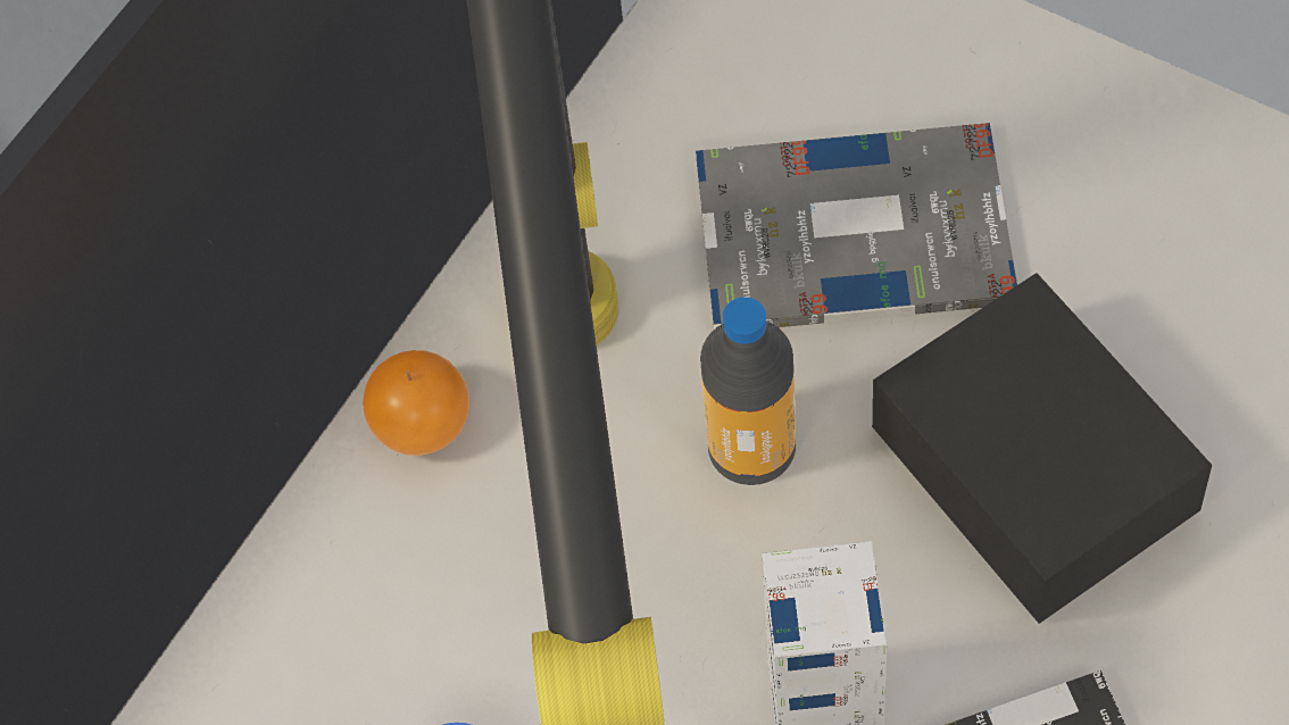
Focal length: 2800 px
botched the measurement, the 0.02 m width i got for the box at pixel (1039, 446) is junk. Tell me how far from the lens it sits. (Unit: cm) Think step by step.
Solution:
True size ≈ 21.2 cm
Edge pixels: (945, 332), (1135, 555)
Apparent size = √((1135 − 945)² + (555 − 332)²) = 293 px
Distance from the camera = focal length × true size / apparent size = 2800 × 21.2 / 293 = 202.6 cm
